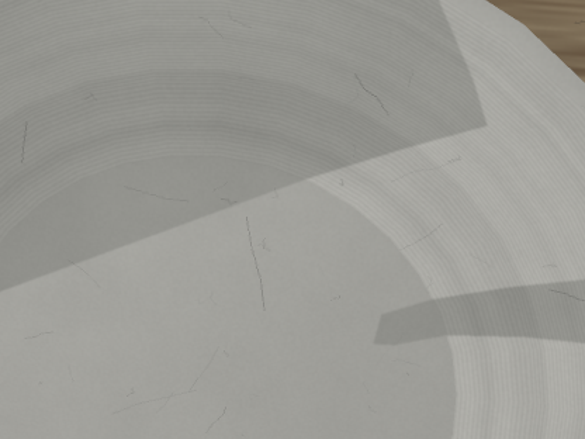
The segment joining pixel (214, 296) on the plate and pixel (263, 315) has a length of 1 centimeter.
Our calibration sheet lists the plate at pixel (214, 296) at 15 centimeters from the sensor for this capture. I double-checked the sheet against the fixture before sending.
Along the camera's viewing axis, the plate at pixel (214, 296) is 15 centimeters out.
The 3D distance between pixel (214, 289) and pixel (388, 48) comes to 6 centimeters.
